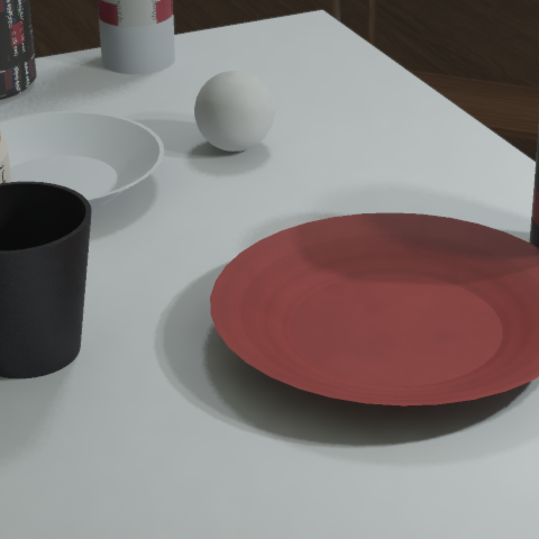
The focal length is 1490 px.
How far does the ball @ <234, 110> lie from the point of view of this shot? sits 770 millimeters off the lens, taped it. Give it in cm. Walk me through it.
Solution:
Depth: about 77.0 cm (as stated)
So the depth is 77.0 cm.
